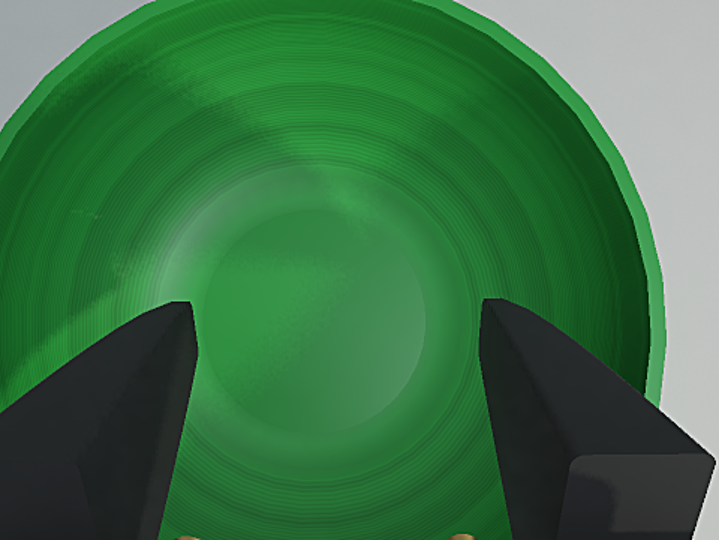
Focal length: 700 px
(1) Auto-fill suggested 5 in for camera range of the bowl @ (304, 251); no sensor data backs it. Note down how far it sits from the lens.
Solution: 6.9 in.
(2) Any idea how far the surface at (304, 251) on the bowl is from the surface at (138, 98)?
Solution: 2.1 in.
